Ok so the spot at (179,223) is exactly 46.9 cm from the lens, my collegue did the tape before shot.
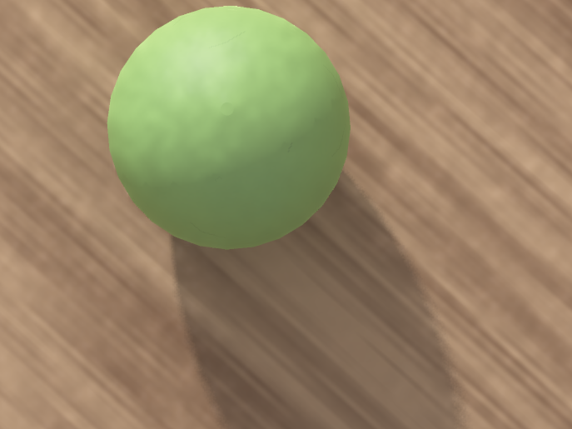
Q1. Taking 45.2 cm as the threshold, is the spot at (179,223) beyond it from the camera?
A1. yes

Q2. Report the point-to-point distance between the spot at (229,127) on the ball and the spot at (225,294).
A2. Measured in 3D, the distance from the spot at (229,127) on the ball to the spot at (225,294) is 5.1 cm.

